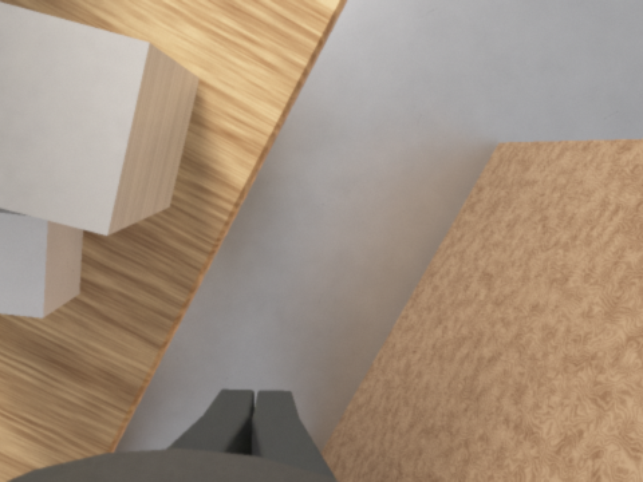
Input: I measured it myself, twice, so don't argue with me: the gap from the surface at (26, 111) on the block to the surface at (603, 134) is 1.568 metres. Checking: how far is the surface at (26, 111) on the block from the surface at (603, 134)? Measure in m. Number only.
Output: 1.568
